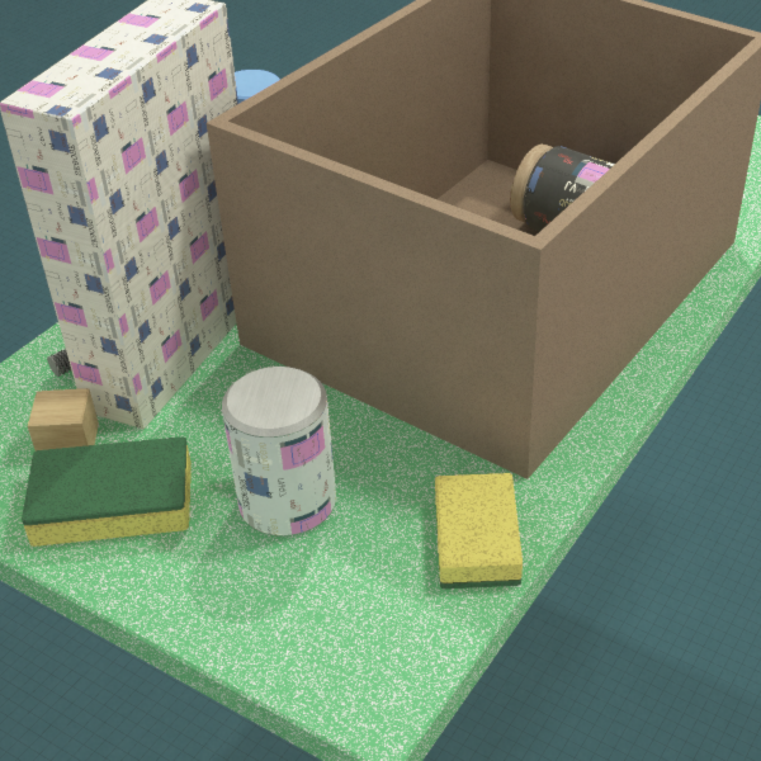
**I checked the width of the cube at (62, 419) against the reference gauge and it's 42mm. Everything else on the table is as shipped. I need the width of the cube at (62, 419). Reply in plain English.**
The span of the cube at (62, 419) from edge to edge is 42mm.

